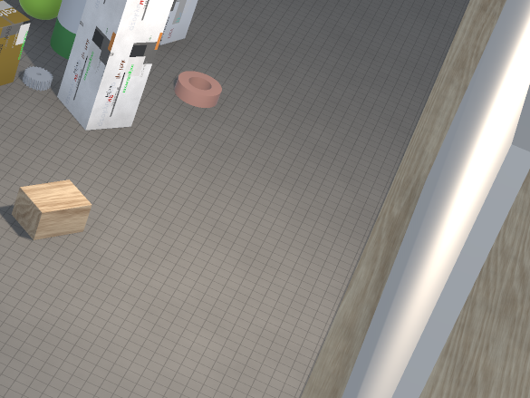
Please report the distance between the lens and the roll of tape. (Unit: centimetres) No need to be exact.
223 centimeters
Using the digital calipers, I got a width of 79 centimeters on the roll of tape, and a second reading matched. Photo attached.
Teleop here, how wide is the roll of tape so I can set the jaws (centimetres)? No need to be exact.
Roughly 6 centimeters. The 79 centimeters figure must have the wrong number or unit.
